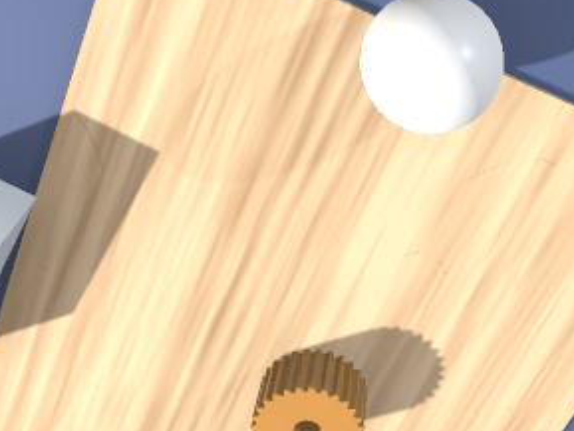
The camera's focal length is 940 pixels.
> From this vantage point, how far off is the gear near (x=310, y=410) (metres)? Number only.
0.352
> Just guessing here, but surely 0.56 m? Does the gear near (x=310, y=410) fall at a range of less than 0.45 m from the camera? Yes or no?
Yes
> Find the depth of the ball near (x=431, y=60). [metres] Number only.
0.257
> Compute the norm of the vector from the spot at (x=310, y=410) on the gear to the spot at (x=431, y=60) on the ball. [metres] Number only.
0.151
